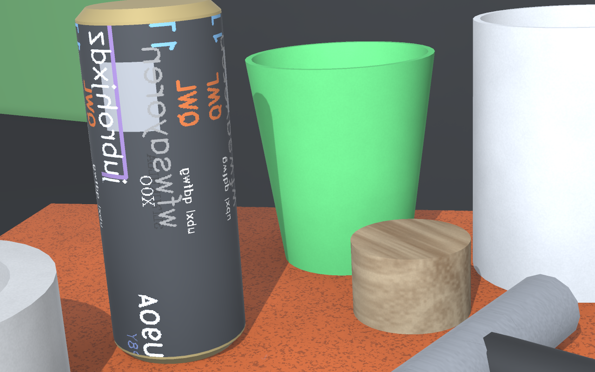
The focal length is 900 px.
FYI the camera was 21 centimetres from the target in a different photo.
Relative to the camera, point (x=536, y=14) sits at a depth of 42.7 centimetres.
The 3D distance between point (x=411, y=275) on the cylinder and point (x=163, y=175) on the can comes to 10.4 centimetres.
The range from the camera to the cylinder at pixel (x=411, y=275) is 35 centimetres.
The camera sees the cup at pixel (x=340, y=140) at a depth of 39.2 centimetres.
